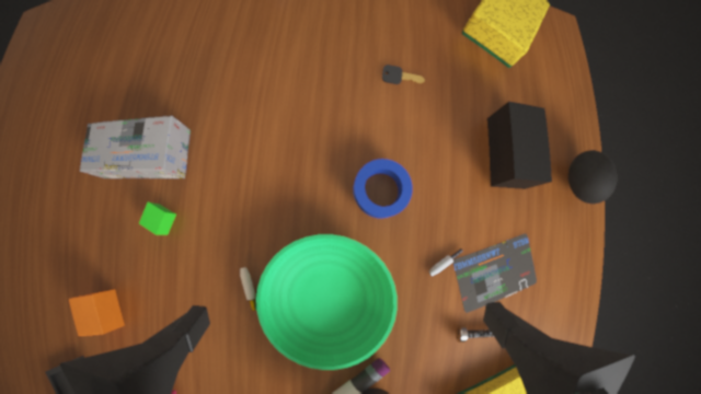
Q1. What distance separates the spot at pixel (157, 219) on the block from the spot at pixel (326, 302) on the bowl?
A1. about 169 mm

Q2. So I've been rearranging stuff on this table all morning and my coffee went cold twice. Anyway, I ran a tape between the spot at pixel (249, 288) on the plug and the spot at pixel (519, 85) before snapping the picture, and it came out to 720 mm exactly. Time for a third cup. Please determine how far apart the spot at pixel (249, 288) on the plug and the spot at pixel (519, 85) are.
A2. 720 mm

